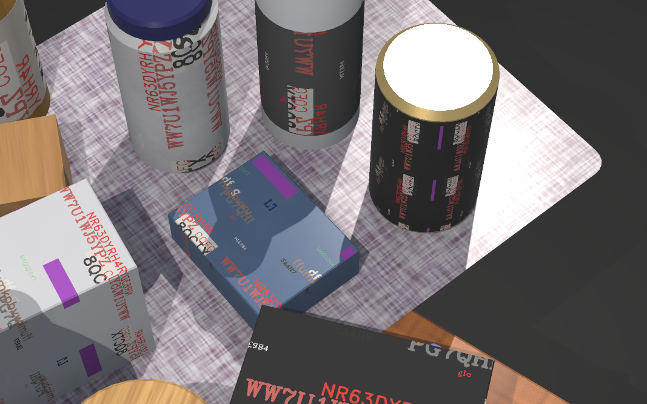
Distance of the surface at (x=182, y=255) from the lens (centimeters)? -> 79.8 cm
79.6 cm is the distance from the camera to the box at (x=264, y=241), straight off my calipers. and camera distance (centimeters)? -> 79.6 cm
